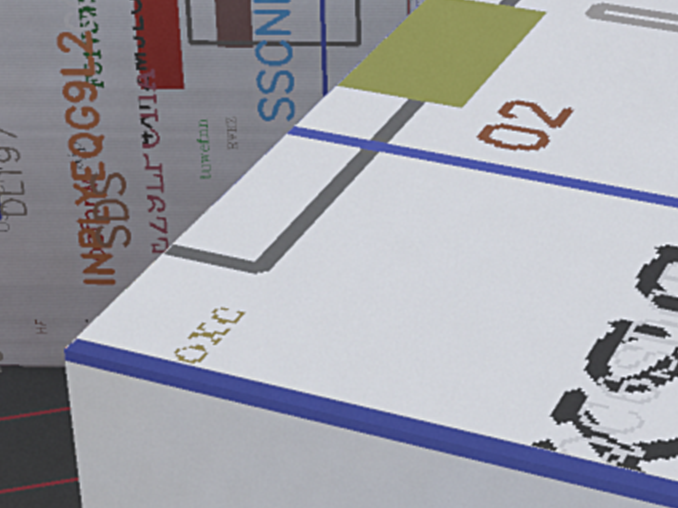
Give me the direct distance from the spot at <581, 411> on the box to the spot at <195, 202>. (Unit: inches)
About 5 inches
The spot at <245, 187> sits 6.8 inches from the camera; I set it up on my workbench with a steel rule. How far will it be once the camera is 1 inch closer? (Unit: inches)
5.8 inches
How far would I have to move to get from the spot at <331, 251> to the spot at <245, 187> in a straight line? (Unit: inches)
About 0.5 inches
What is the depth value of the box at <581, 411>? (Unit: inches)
About 5.6 inches
